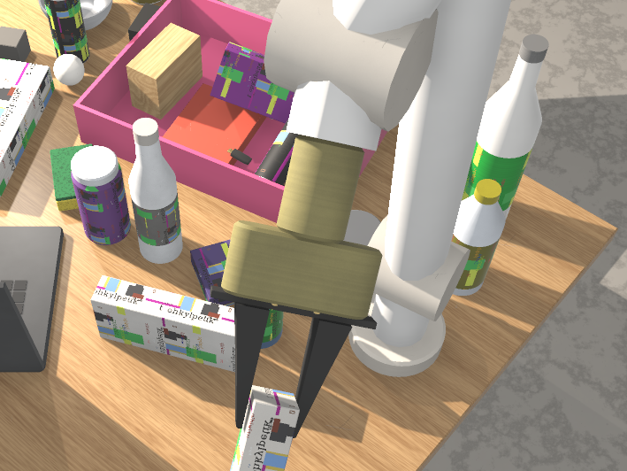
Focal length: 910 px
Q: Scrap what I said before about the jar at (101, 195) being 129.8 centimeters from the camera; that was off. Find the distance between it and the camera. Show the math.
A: Actual size ≈ 14.0 cm
Edges: (90, 146), (110, 243)
Size in pixels = √((110 - 90)² + (243 - 146)²) = 99 px
Distance from the camera = focal length · actual size / size in pixels = 910 · 14.0 / 99 = 128.7 cm
